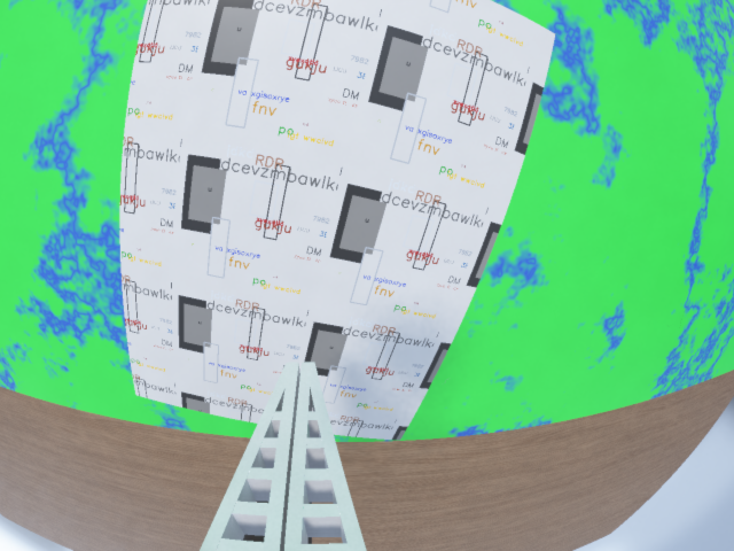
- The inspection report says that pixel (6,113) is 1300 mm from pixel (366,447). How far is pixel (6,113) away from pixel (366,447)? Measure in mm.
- 1300 mm
